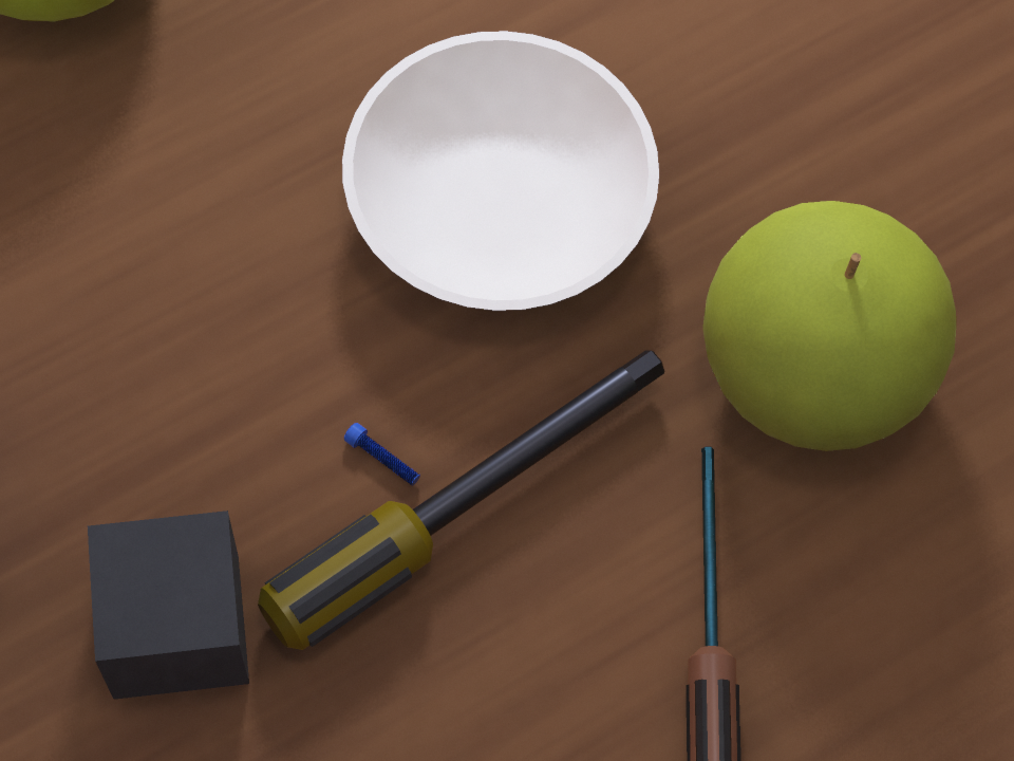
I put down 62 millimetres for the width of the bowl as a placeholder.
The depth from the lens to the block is 563 millimetres.
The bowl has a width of 89 millimetres.
